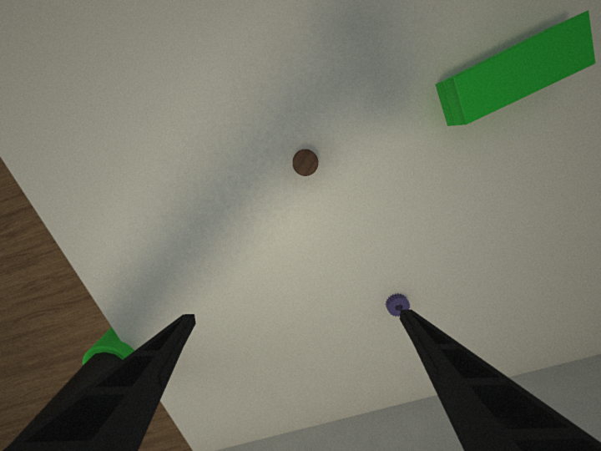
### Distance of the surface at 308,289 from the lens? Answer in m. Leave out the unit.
0.467

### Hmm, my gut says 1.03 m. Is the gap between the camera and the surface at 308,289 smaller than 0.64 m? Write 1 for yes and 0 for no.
1

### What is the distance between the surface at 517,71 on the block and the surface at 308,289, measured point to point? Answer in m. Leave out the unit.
0.405

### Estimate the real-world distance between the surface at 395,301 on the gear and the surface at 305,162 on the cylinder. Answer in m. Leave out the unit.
0.275

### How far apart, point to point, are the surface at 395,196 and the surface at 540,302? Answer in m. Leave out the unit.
0.332

